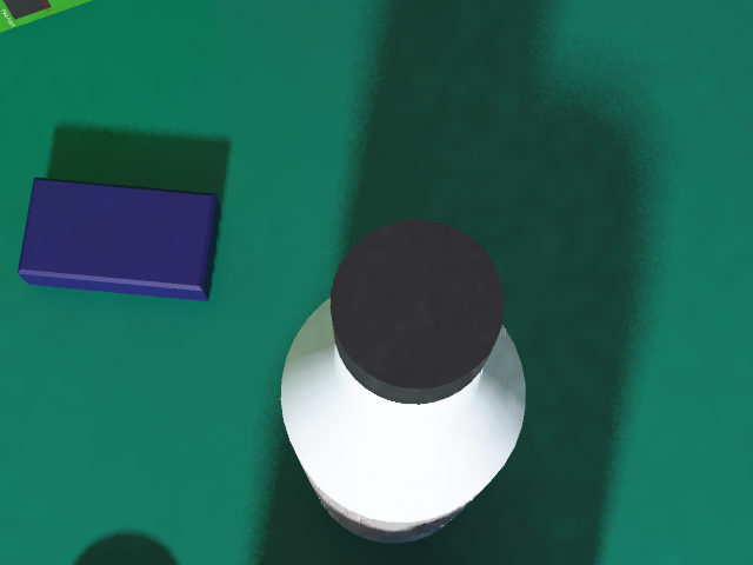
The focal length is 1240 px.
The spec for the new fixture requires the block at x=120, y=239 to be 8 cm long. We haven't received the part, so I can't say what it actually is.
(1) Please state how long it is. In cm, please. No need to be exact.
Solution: 7 cm.
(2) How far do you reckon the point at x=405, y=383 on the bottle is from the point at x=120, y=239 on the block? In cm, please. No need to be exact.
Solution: 25 cm.
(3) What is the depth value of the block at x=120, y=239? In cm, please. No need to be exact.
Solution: 44 cm.
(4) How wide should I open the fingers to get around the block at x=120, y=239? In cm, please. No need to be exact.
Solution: 4 cm.
